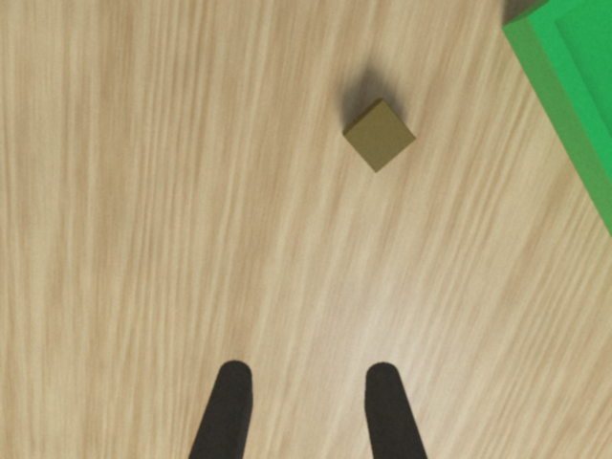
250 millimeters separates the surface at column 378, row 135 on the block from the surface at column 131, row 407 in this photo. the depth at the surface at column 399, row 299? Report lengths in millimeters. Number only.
245

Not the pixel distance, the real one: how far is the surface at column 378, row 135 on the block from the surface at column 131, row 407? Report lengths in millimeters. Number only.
250

